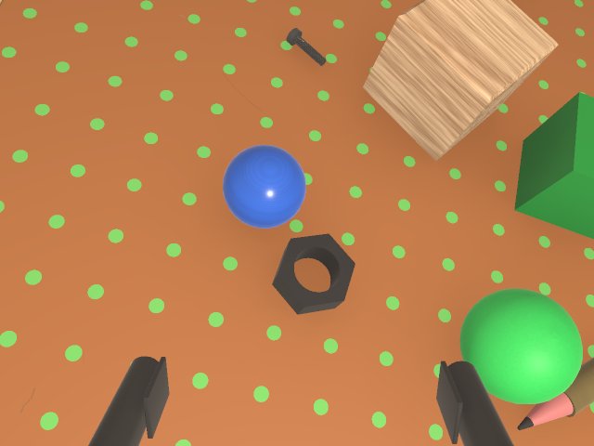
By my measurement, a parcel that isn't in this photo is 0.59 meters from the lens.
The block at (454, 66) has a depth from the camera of 0.19 meters.
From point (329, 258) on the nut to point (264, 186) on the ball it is 0.04 meters.
